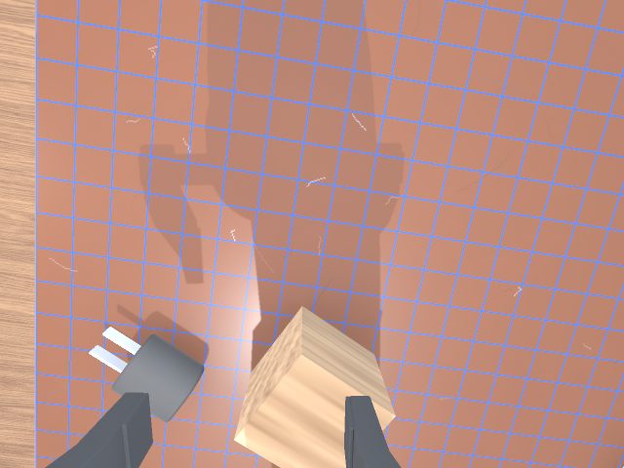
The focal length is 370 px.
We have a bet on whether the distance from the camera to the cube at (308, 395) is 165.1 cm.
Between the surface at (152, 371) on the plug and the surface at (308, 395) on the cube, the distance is 7.8 cm.
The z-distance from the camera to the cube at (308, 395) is 15 cm.
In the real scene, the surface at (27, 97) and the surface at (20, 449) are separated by 110.8 cm, point to point.
